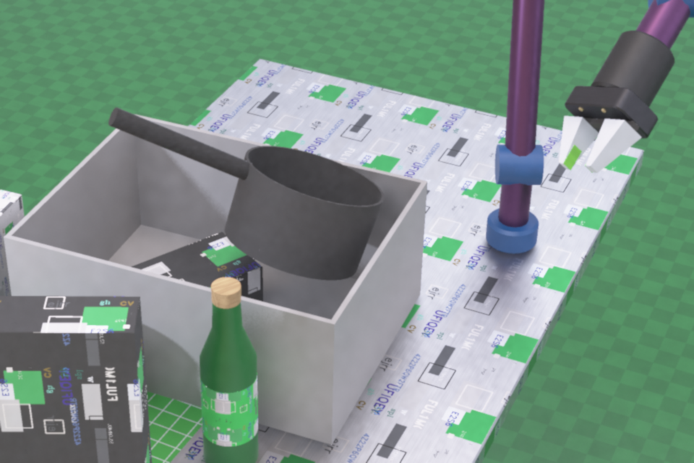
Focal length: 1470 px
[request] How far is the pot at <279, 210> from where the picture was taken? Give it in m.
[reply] 1.65
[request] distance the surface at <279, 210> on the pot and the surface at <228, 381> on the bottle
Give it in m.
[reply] 0.23
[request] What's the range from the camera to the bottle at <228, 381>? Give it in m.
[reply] 1.51
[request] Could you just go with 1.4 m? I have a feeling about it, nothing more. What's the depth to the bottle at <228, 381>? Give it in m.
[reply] 1.51
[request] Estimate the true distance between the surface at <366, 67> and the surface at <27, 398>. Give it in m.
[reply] 2.51
